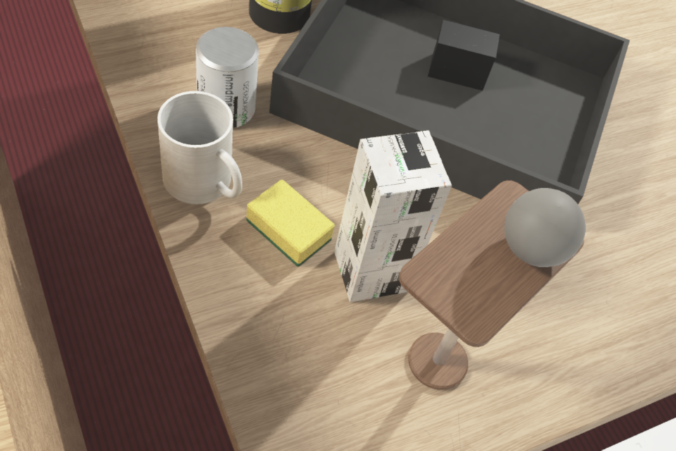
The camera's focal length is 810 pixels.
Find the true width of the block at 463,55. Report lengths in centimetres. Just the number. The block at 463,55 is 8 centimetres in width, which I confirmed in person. 8
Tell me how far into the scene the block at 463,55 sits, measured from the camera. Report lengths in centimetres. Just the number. 108.4
